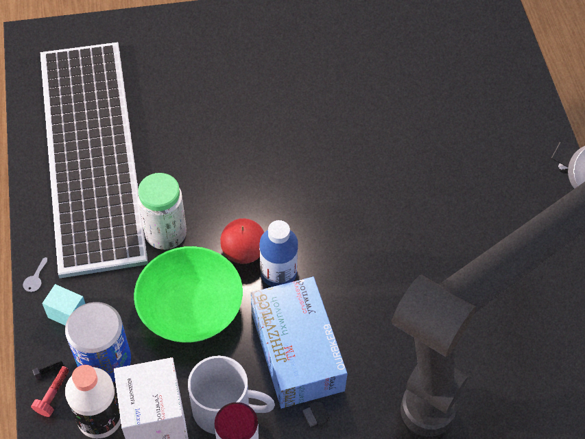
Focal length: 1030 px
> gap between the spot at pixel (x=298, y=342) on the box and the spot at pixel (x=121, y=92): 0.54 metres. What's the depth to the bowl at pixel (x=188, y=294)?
That's 1.46 metres.
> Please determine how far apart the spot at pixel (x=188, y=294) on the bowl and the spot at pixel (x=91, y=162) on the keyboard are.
Straight line: 0.27 metres.
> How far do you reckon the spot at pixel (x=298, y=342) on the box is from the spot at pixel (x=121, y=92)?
It's 0.54 metres, as stated.
